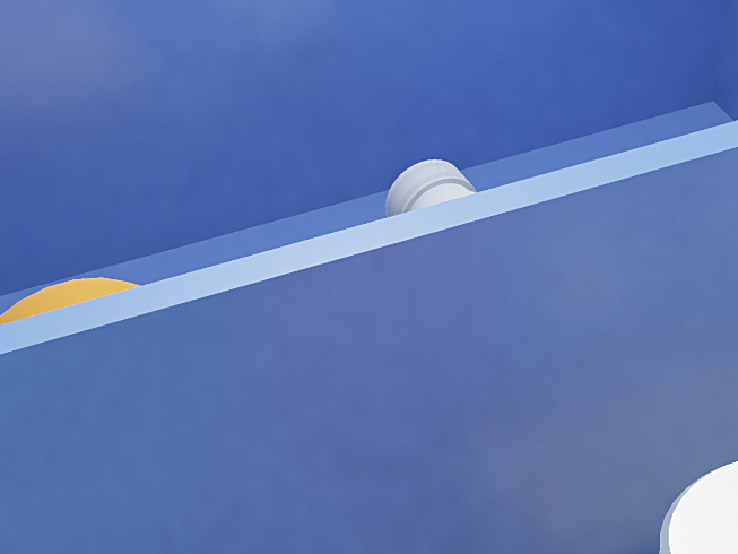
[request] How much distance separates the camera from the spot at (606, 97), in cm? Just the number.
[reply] 100.3
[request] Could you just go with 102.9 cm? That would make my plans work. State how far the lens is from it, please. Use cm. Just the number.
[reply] 100.3
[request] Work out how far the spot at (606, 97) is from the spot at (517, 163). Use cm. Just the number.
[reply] 4.3
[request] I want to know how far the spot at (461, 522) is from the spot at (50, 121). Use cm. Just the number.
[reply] 25.1
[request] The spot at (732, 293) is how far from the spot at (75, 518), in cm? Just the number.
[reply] 18.9
